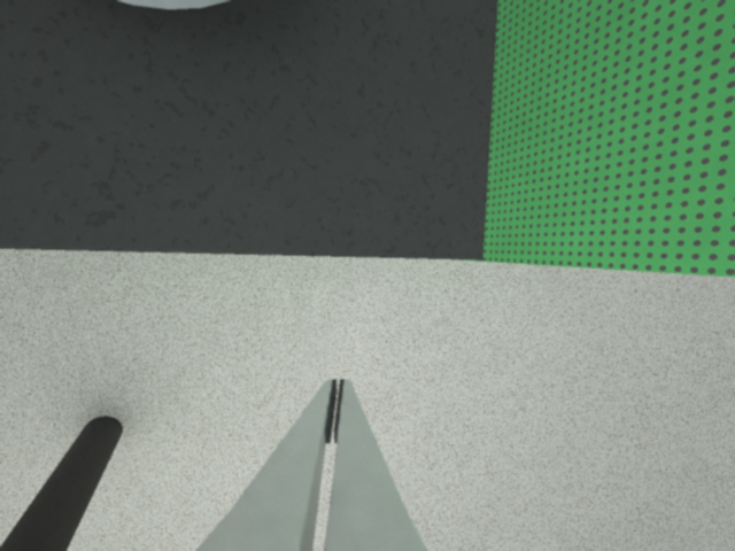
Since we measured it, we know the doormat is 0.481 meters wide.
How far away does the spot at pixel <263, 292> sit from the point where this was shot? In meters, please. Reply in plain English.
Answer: The camera sees the spot at pixel <263, 292> at a depth of 1.065 meters.
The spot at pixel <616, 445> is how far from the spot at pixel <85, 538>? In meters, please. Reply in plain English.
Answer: The spot at pixel <85, 538> and the spot at pixel <616, 445> are 2.316 meters apart.
